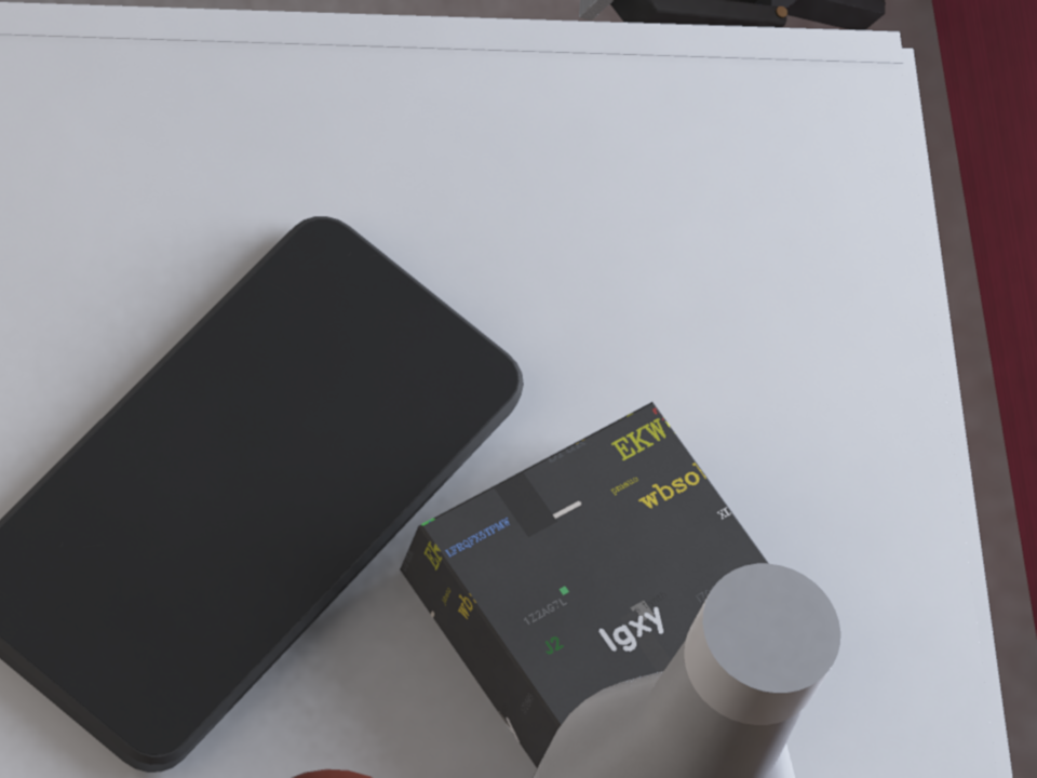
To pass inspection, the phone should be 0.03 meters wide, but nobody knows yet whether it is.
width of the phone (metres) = 0.08
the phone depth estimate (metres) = 1.32
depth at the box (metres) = 1.31
